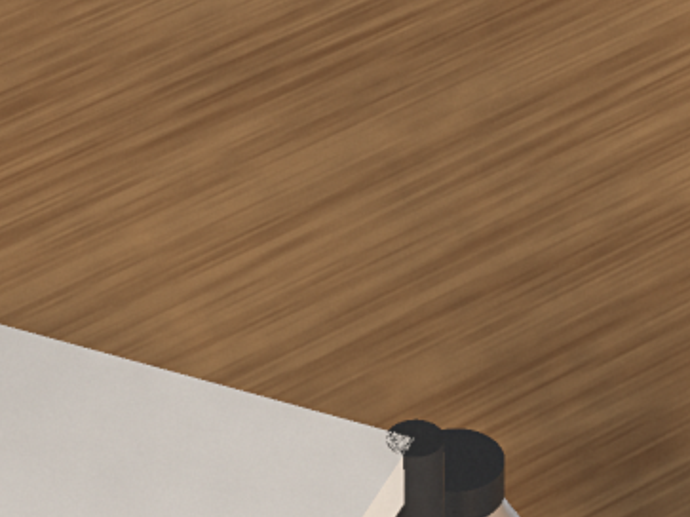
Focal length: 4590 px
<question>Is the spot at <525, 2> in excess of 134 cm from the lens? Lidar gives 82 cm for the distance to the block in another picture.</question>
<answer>yes</answer>
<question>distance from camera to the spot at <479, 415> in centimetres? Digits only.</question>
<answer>166</answer>
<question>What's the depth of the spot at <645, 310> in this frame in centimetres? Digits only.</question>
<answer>170</answer>
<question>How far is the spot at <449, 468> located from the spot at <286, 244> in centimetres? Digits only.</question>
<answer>34</answer>
